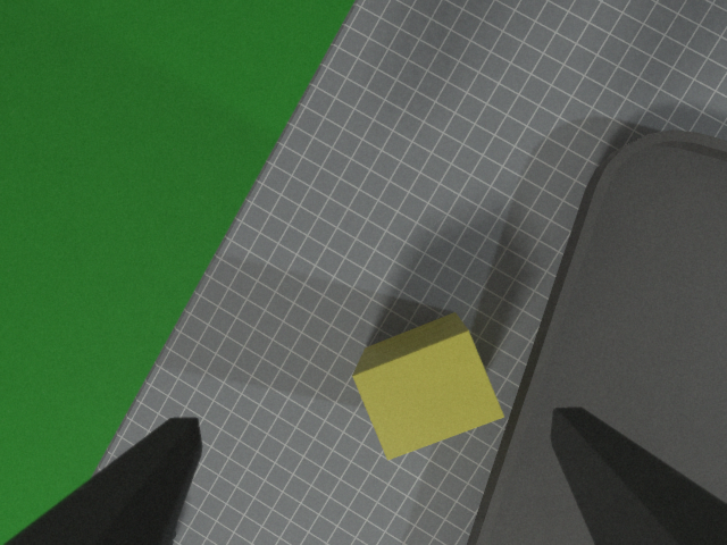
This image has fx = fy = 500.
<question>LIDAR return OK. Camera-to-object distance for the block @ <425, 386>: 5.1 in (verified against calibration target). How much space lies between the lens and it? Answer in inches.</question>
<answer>5.1 in</answer>
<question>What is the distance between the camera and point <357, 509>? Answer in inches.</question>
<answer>6.8 in</answer>
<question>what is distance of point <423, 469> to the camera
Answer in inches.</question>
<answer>6.7 in</answer>
